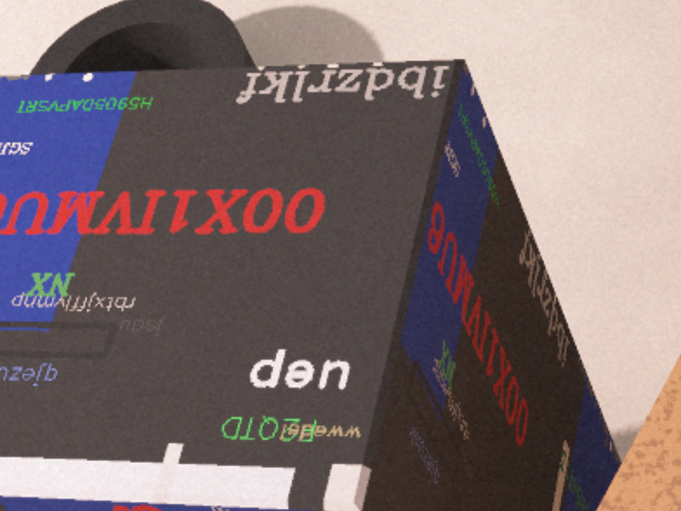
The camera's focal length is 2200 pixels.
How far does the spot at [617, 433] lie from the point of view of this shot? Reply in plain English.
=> 37.2 centimeters from the camera.
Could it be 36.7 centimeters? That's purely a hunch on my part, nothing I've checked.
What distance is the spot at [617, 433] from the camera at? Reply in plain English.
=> It's 37.2 centimeters away.
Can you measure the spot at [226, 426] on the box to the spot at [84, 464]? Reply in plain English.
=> Roughly 1.7 centimeters.
